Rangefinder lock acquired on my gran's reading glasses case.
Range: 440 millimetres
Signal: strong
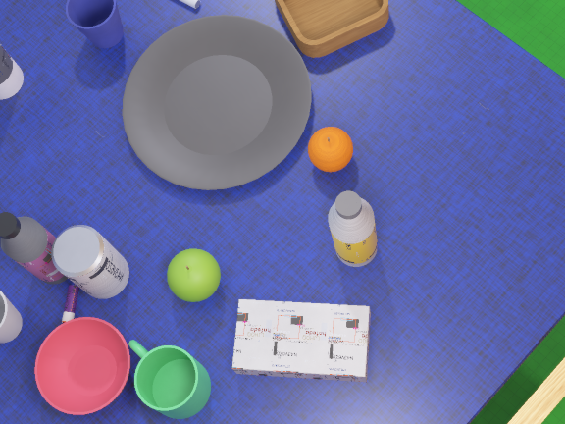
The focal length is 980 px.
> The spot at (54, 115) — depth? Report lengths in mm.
The distance from the camera to the spot at (54, 115) is 1395 millimetres.
